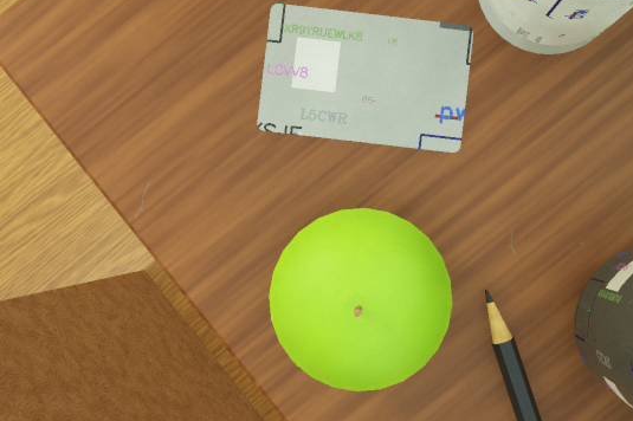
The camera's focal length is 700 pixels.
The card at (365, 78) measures 5.3 cm across.
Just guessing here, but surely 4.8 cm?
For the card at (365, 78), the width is 5.3 cm.
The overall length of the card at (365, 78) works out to 8.6 cm.
